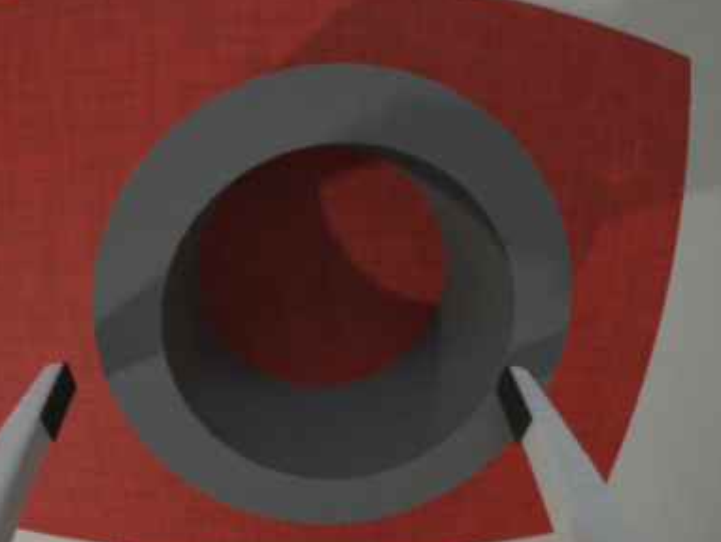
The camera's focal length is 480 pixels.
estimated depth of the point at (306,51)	12.6 cm
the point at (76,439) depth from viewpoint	14.3 cm
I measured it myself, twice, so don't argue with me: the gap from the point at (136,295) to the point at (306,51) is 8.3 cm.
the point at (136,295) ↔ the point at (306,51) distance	8.3 cm
